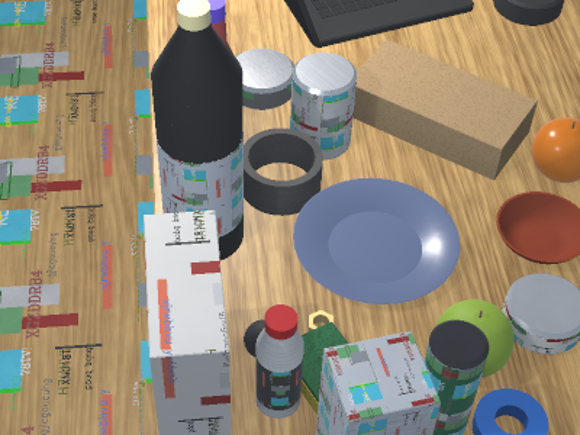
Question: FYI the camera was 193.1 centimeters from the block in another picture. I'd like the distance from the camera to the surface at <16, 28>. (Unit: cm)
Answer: 242.4 centimeters

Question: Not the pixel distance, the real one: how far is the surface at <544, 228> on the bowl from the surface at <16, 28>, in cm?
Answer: 157.9 centimeters

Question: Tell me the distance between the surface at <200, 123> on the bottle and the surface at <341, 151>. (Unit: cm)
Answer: 30.1 centimeters

